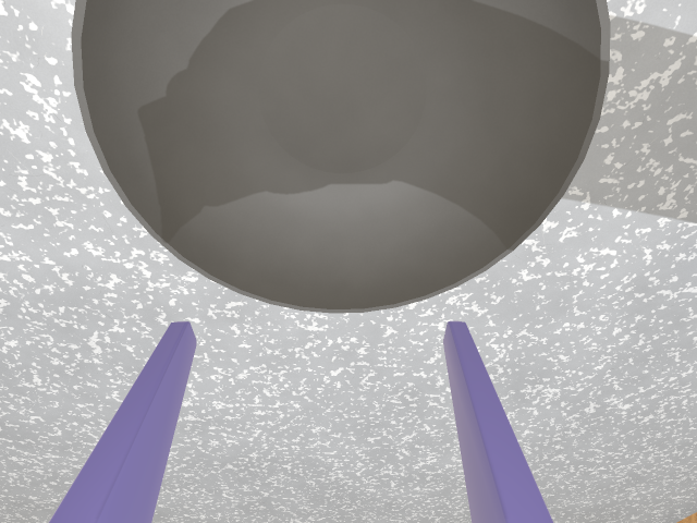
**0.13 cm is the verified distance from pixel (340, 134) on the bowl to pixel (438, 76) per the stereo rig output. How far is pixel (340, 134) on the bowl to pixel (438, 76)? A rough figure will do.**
I think there's been a mix-up: it looks like 5 cm, not 0.13 cm.

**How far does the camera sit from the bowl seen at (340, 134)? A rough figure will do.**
22 cm

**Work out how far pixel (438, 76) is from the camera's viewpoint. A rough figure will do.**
20 cm

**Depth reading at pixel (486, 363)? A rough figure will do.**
36 cm

